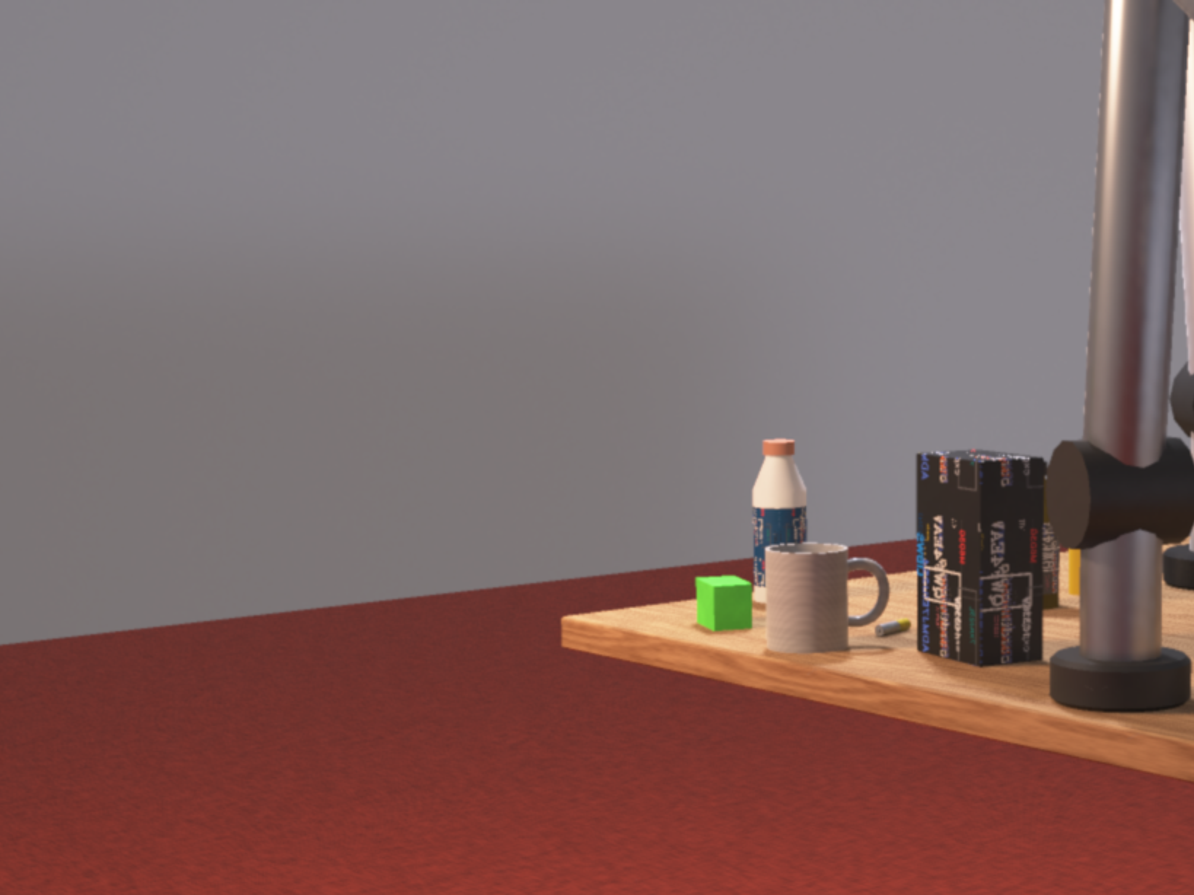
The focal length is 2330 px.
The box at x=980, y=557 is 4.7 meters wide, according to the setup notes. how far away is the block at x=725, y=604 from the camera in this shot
2.08 meters.
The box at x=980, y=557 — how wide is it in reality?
4.7 meters can't be right. It looks like about 0.11 meters.
